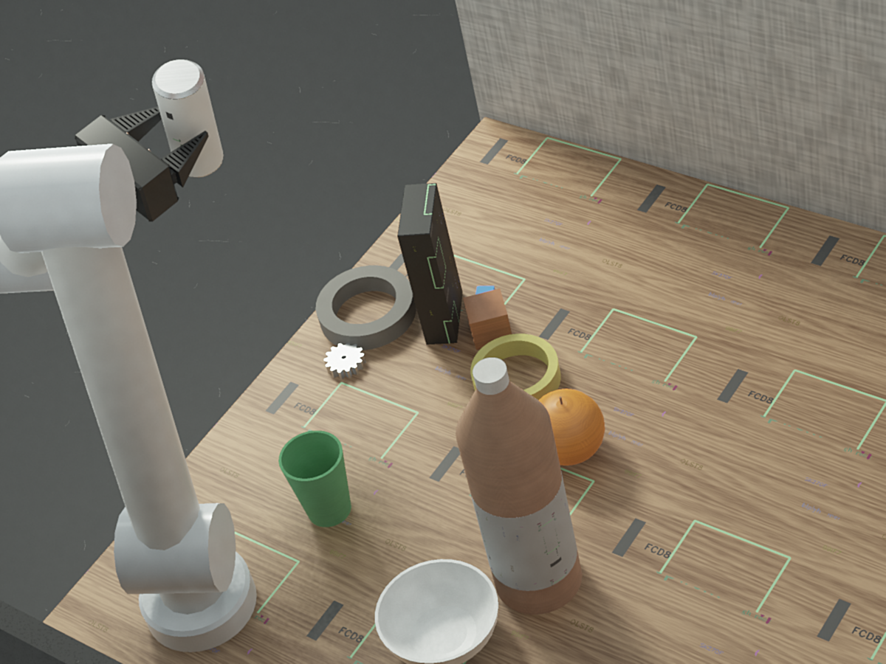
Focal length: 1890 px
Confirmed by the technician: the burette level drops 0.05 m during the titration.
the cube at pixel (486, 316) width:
0.04 m
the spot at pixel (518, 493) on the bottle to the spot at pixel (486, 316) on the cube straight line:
0.4 m
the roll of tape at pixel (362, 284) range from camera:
2.21 m
